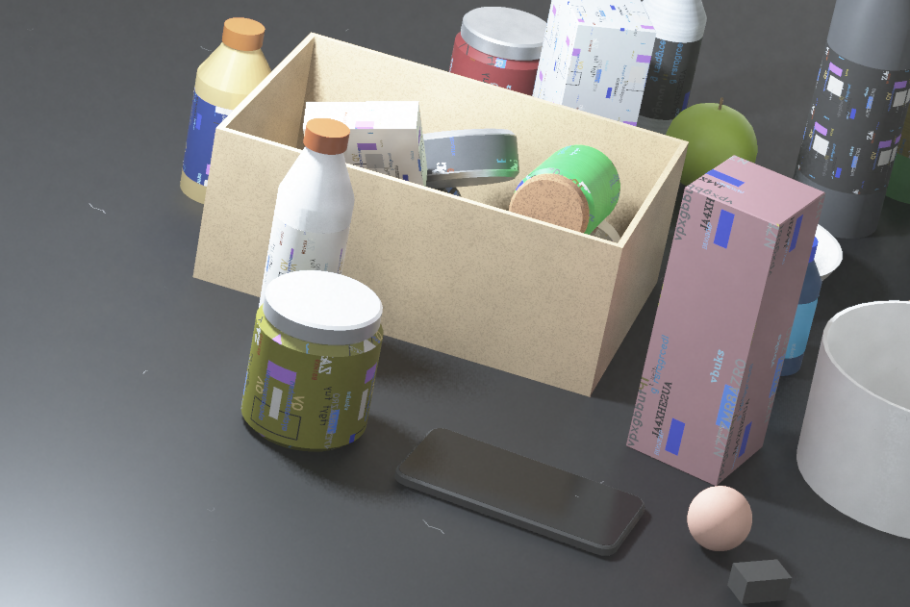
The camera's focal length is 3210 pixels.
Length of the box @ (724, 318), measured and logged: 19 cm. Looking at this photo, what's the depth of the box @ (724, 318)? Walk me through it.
Physical size ≈ 19.0 cm, as given
Edges: (685, 472), (761, 166)
Apparent size = sqrt((761 - 685)^2 + (472 - 166)^2) = 315 px
Distance = focal length * physical size / apparent size = 3210 * 19.0 / 315 = 193.6 cm
